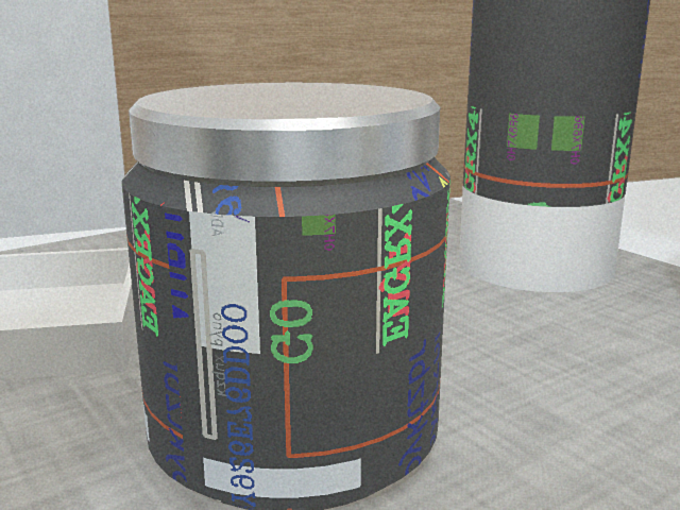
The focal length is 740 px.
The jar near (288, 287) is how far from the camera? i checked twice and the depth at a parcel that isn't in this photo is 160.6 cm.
Somewhere near 16.4 cm.

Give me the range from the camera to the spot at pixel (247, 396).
Looks like 17.4 cm.

